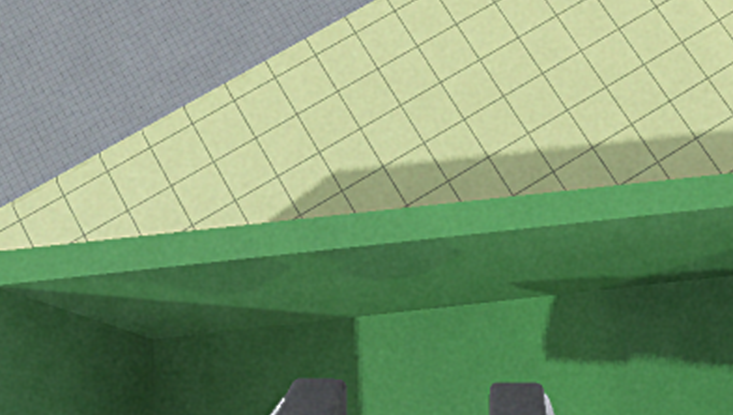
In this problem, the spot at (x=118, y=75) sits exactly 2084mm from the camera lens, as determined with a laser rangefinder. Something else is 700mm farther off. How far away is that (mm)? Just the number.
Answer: 2784
